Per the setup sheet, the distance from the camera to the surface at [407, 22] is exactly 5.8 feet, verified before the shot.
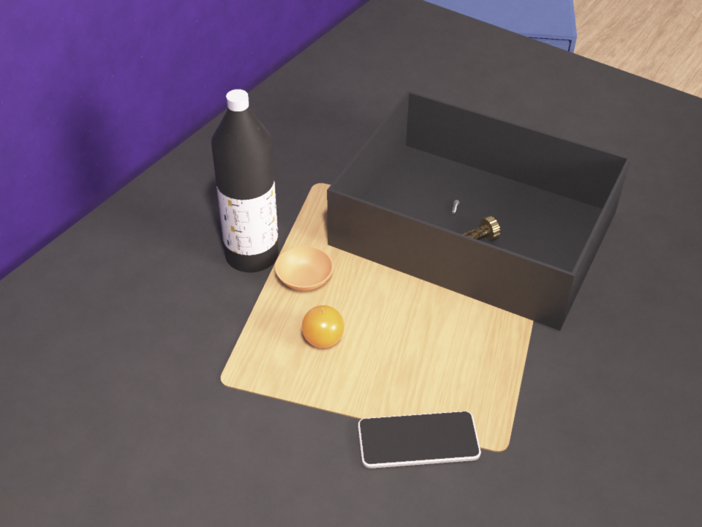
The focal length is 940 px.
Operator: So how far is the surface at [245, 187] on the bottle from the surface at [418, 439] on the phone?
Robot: 1.3 feet
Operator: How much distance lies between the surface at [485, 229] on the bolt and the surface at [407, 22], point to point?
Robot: 2 feet
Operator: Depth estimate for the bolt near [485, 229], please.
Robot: 4.4 feet
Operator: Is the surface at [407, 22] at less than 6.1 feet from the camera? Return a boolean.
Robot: True
